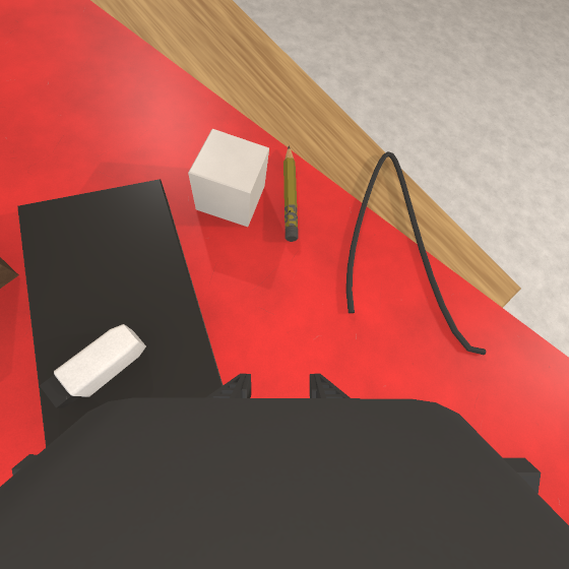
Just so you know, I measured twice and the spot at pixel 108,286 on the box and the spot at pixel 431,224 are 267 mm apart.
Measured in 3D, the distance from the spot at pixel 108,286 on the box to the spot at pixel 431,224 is 267 mm.
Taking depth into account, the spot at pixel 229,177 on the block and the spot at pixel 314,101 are 174 mm apart.
